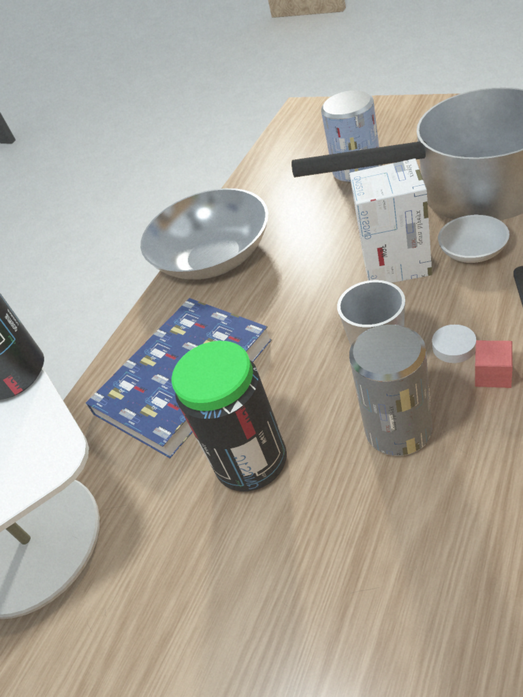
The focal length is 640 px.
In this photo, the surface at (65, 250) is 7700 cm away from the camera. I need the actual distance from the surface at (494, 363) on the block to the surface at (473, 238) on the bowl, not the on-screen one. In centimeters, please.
23.6 cm
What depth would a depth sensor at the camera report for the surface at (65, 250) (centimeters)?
That 7700 cm doesn't fit this picture. I'd estimate 243 cm.
